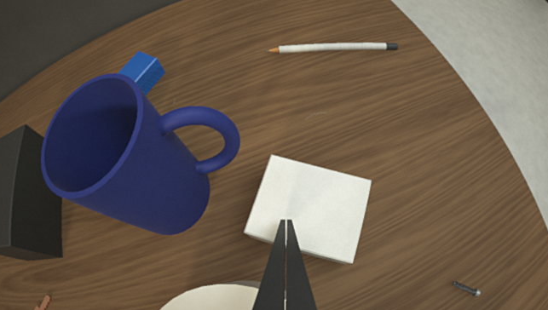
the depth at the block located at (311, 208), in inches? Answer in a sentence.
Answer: The range from the camera to the block located at (311, 208) is 6.4 inches.
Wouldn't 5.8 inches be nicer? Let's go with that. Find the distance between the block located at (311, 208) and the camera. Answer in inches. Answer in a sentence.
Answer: The block located at (311, 208) has a depth from the camera of 6.4 inches.
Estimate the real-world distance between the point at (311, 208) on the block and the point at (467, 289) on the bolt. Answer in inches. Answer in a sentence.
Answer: Measured in 3D, the distance from the point at (311, 208) on the block to the point at (467, 289) on the bolt is 5.5 inches.
